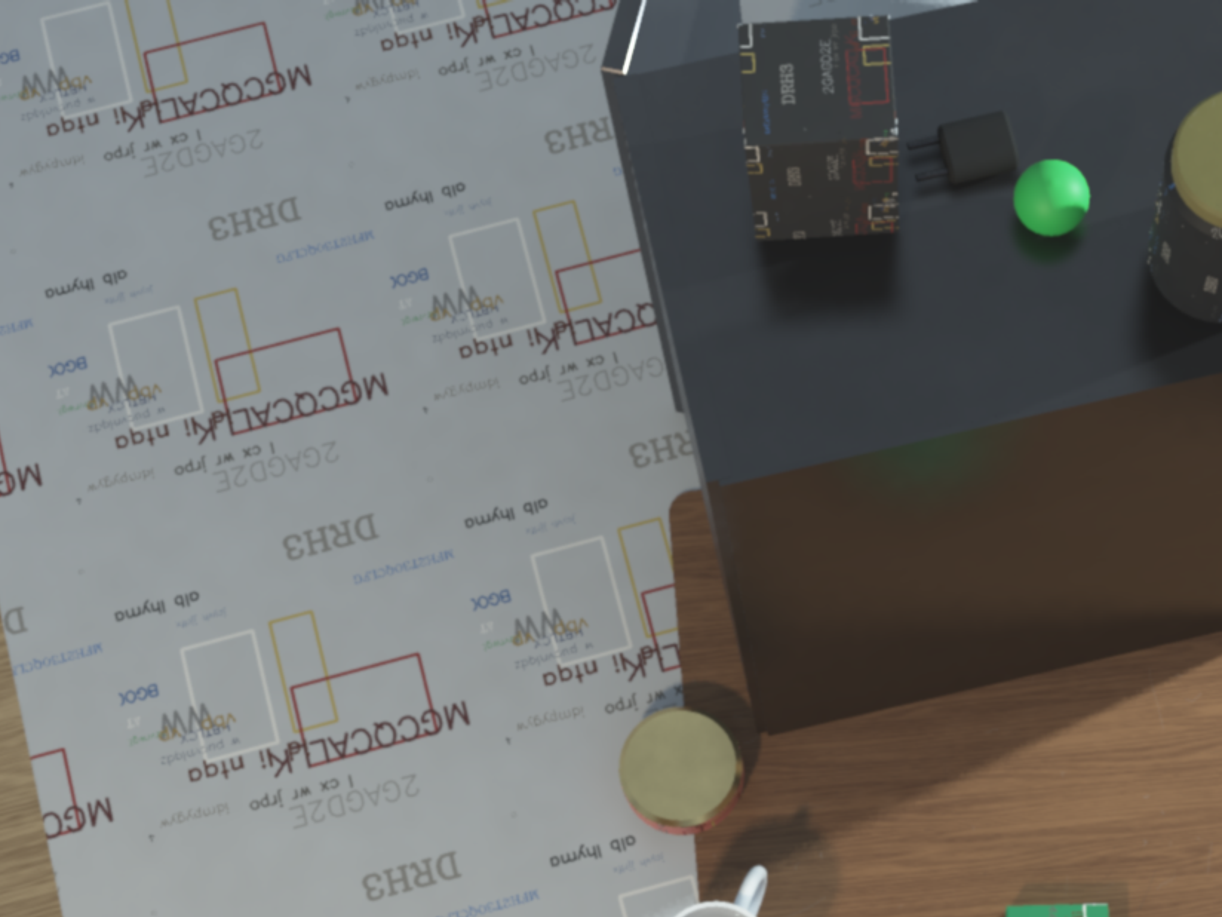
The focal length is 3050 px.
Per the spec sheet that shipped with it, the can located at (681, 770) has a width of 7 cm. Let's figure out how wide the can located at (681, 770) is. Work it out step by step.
Physical size ≈ 7.0 cm (as stated)
There's nothing to calculate: the width is 7.0 cm.
